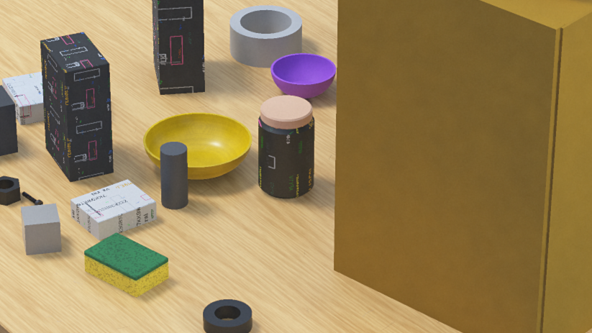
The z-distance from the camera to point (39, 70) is 3.54 m.
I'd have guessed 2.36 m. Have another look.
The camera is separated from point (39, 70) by 3.54 m.
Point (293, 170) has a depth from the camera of 3.21 m.
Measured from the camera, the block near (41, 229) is 3.1 m away.
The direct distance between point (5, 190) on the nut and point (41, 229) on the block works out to 0.13 m.
